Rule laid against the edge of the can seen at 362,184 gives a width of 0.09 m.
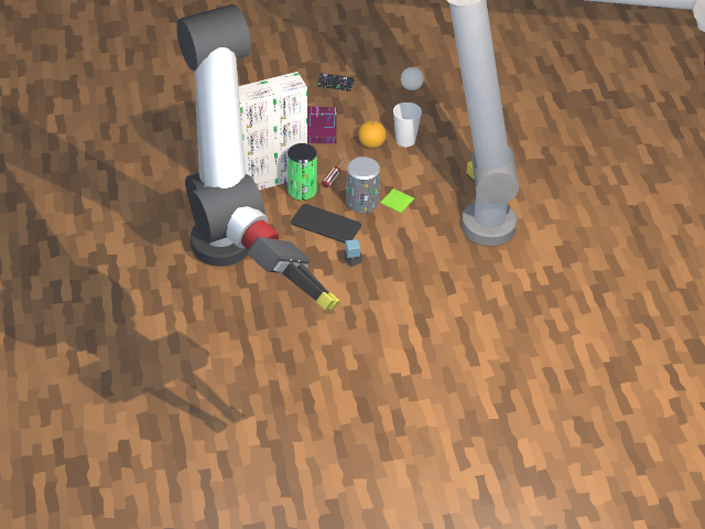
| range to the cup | 4.58 m |
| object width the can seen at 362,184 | 0.09 m |
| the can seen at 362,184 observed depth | 4.37 m |
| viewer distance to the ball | 4.81 m |
